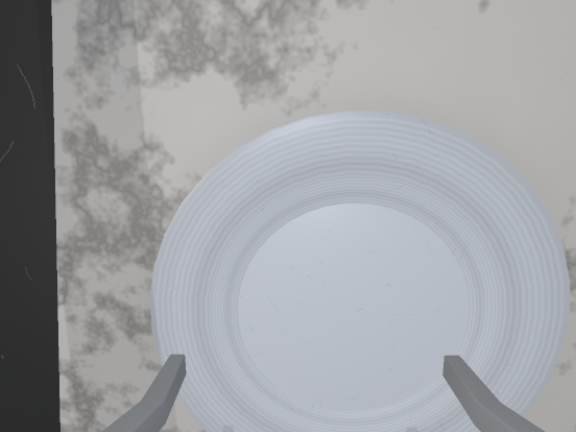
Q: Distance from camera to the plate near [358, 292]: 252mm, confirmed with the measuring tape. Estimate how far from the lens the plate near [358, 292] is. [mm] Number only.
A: 252
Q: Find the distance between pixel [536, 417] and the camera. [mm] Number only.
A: 275
